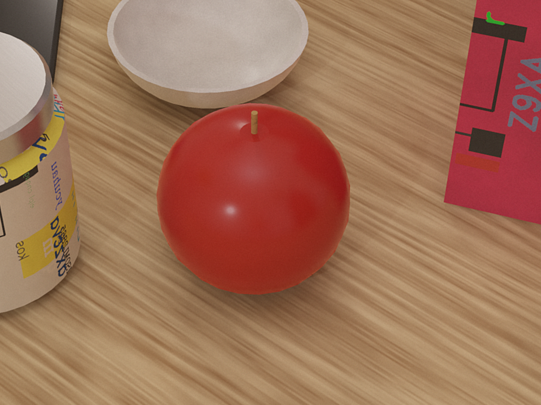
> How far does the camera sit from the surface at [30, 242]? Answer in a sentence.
Along the camera's viewing axis, the surface at [30, 242] is 0.493 metres out.
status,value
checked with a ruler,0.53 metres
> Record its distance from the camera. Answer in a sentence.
The camera sees the surface at [30, 242] at a depth of 0.53 metres.
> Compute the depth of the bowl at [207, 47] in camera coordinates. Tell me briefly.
The camera depth at the bowl at [207, 47] is 0.689 metres.
